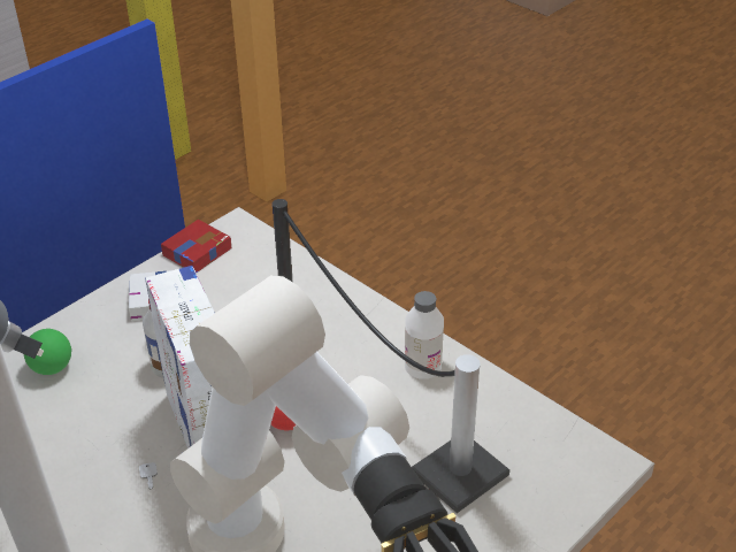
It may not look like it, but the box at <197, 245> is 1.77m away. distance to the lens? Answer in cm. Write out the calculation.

Depth ≈ 177.0 cm (from the question)
So the depth is 177.0 cm.
